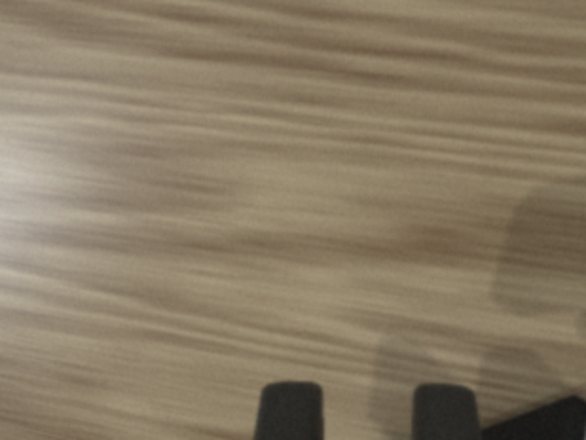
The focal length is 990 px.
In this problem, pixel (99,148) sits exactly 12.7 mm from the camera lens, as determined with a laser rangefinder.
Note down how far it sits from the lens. Roughly 12.7 centimeters. The 12.7 mm figure must have the wrong number or unit.
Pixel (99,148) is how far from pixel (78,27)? approx 1.6 centimeters
